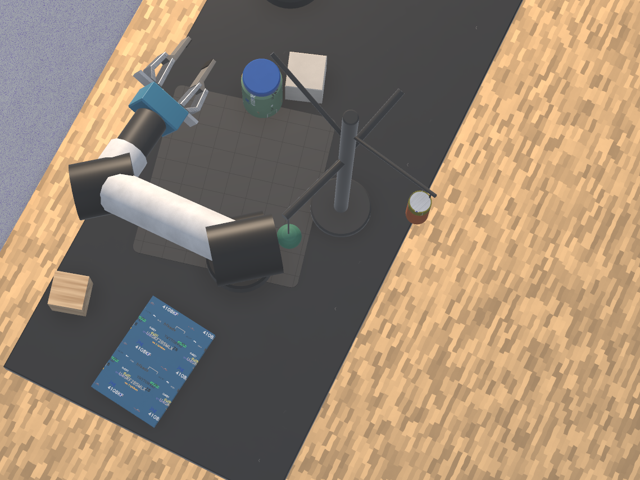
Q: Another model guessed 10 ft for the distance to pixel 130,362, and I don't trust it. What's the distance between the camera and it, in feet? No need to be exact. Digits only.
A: 8
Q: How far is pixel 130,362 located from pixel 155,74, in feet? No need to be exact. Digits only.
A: 4
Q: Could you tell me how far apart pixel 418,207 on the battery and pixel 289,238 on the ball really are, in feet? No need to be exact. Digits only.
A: 1
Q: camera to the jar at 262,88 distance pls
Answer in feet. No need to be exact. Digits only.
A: 8
